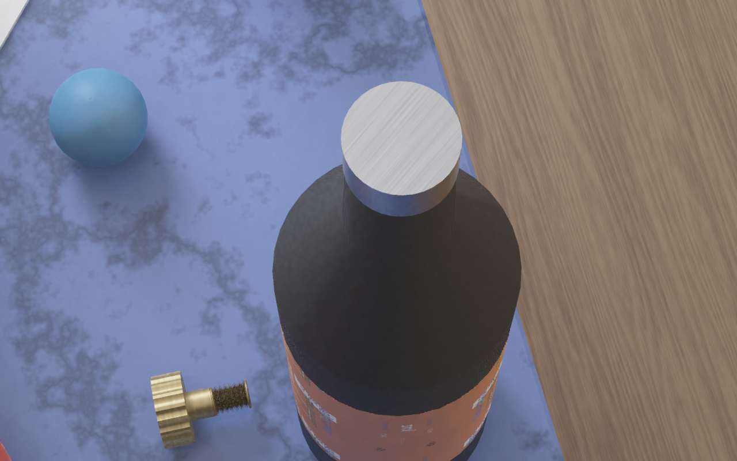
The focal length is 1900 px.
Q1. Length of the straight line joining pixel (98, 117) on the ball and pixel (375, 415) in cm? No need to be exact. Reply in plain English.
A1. Looks like 21 centimetres.

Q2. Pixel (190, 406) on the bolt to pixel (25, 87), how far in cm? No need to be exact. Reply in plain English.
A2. They're about 16 centimetres apart.

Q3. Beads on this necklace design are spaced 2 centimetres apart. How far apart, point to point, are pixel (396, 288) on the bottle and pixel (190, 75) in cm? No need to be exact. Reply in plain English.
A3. About 29 centimetres.

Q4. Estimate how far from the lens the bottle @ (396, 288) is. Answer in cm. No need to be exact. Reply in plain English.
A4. 53 centimetres or so.

